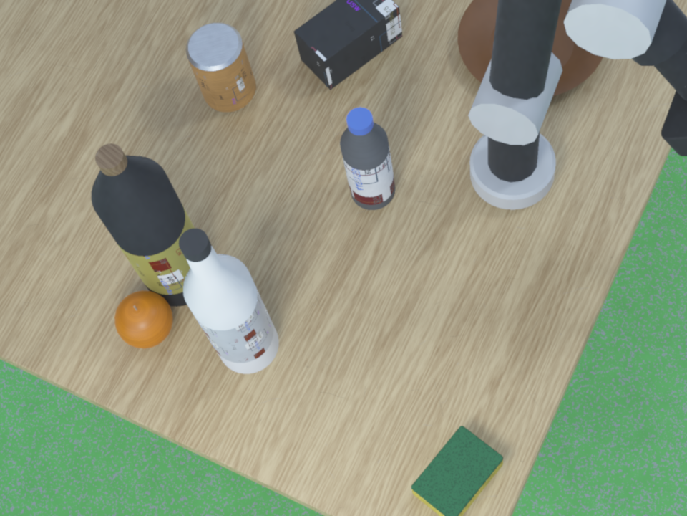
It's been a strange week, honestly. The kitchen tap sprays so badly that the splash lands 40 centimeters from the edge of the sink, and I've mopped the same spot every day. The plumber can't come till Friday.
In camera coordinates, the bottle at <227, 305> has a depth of 124.5 centimeters.
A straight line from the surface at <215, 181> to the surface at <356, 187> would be 20.5 centimeters long.
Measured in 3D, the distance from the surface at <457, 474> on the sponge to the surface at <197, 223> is 47.1 centimeters.
